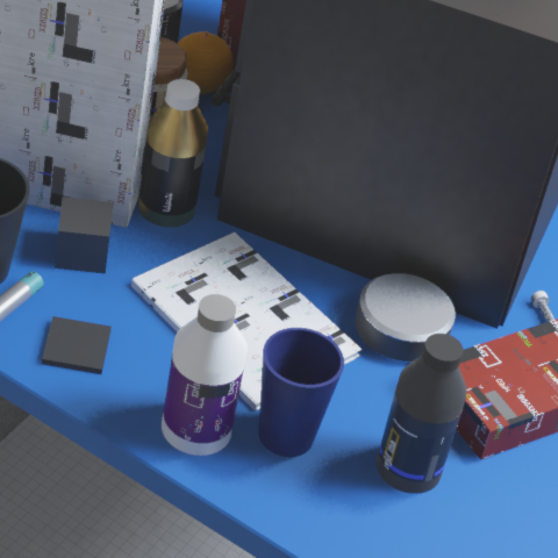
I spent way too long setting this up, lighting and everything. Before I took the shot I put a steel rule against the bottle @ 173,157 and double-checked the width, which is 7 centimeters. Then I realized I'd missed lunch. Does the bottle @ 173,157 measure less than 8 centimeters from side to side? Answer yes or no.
Yes
